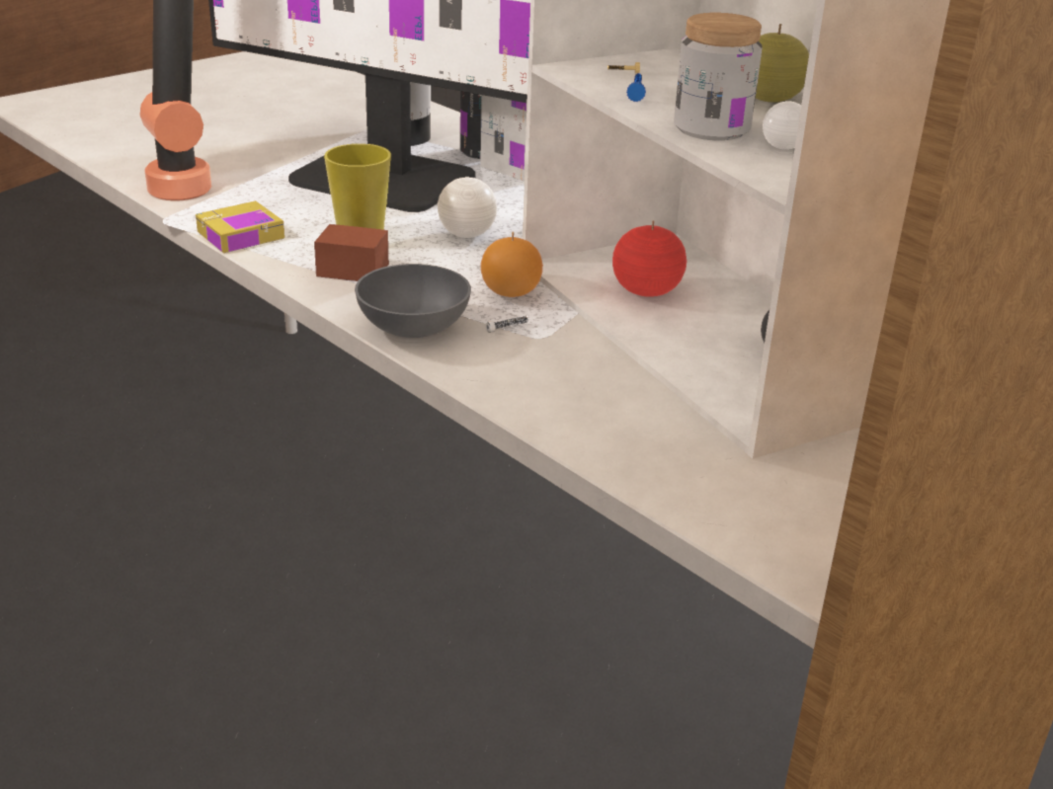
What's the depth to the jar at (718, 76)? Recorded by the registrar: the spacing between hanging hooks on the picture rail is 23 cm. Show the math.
True size ≈ 11.3 cm
Opposite edges: (709, 140), (726, 12)
Size in pixels = √((726 − 709)² + (140 − 12)²) = 129 px
Focal length ≈ 1210 px
Depth = focal length × true size / size in pixels = 1210 × 11.3 / 129 = 106.0 cm
